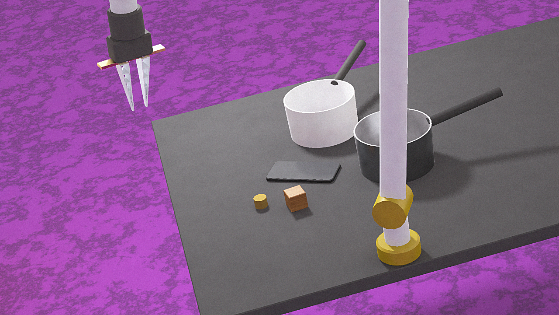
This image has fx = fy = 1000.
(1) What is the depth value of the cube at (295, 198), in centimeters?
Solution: 210cm
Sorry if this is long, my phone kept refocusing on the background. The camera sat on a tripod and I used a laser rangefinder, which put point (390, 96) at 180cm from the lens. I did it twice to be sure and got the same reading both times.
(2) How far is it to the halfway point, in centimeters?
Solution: 90cm
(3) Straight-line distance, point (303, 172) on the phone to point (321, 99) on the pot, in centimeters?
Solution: 30cm
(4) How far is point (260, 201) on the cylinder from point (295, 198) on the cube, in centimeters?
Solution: 9cm
